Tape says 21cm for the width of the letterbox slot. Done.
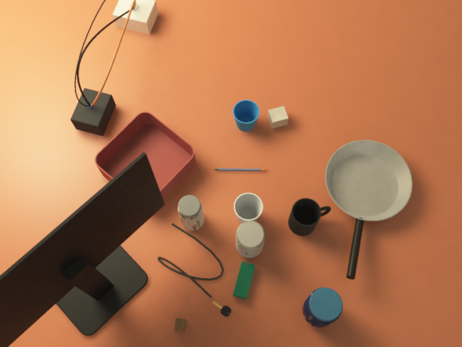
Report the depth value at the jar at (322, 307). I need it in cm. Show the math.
Real span ≈ 8.3 cm
Opposite edges: (311, 292), (333, 321)
Apparent span = √((333 - 311)² + (321 - 292)²) = 36 px
Focal length ≈ 540 px
Depth = focal length × real span / apparent span = 540 × 8.3 / 36 = 124.5 cm
